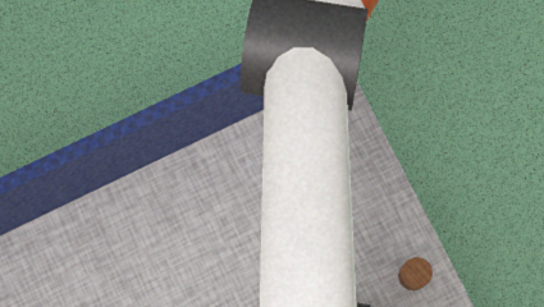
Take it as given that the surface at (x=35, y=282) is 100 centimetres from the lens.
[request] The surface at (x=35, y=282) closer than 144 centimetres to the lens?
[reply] yep
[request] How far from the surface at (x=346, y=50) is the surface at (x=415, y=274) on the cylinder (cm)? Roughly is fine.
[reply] 36 centimetres
